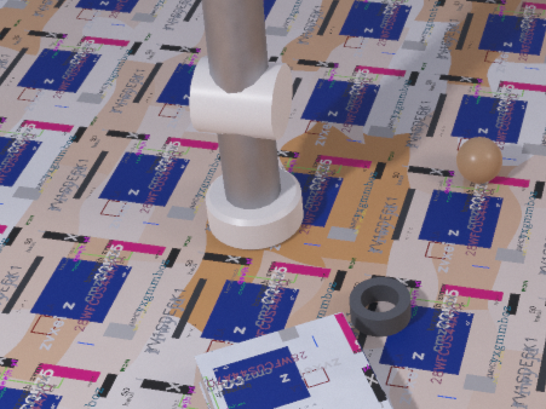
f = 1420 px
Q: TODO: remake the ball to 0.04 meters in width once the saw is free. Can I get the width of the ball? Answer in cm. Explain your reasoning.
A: Depth ~ 130.2 cm
Endpoints: (457, 159), (501, 159)
Span in the image = 501 - 457 = 44 px
Actual span = depth * span in the image / focal length = 130.2 * 44 / 1420 = 4.0 cm
